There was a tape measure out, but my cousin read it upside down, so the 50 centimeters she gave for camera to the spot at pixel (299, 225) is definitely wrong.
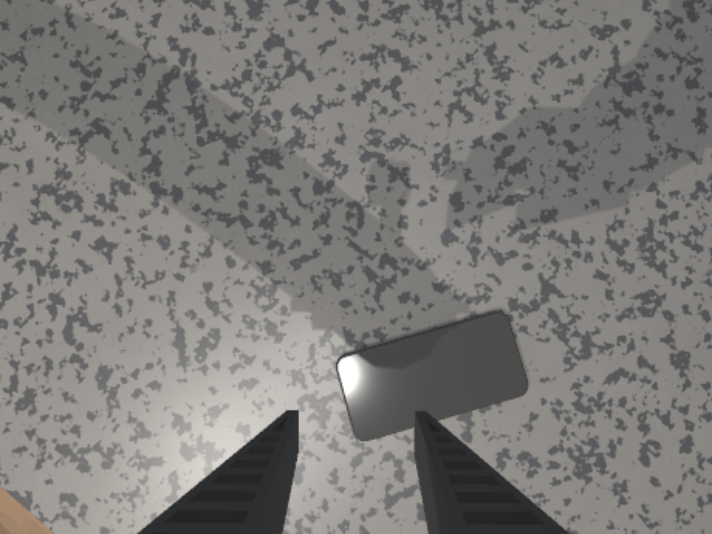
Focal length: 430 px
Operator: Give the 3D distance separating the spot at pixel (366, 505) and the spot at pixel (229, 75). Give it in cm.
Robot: 38.1
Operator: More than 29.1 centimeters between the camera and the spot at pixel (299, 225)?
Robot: yes
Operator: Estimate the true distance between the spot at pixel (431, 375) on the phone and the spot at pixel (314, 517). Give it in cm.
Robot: 15
